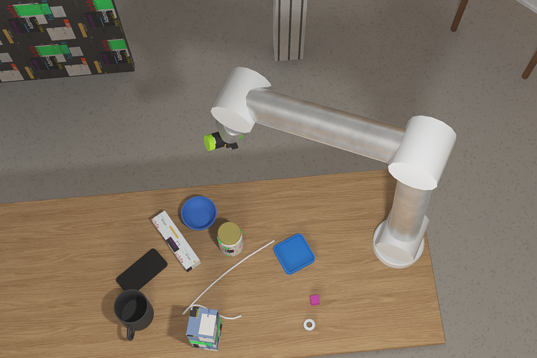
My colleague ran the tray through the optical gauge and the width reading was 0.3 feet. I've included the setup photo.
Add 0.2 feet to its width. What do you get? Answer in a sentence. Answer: That comes to 0.5 feet.
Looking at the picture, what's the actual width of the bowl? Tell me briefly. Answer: 0.3 feet wide.
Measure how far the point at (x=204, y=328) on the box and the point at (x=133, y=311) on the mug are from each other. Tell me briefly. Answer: 1 foot
